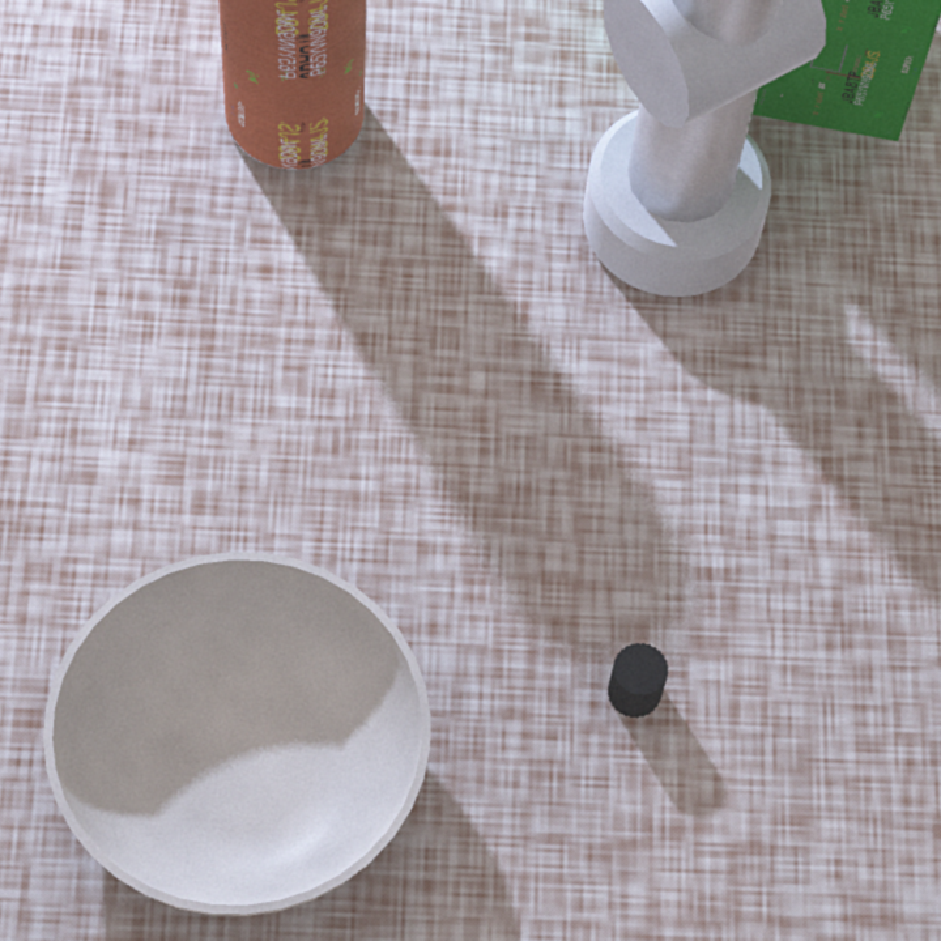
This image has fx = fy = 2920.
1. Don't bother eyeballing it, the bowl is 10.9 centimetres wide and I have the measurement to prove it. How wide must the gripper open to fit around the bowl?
10.9 centimetres.
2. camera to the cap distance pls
86.9 centimetres.
